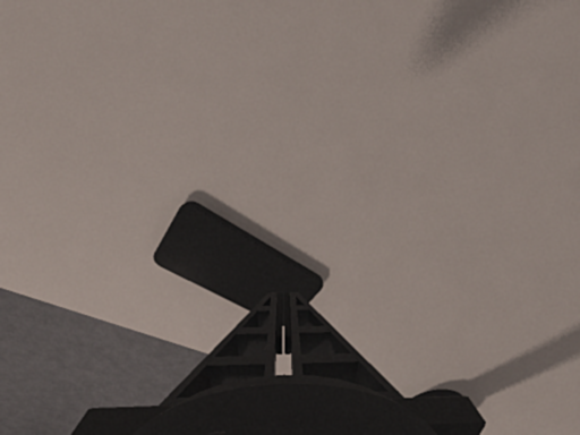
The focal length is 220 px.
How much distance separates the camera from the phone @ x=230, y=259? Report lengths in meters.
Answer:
0.187 meters.
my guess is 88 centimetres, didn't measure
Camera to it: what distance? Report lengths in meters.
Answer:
0.187 meters.
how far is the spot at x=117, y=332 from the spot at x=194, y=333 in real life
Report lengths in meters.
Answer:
1.505 meters.
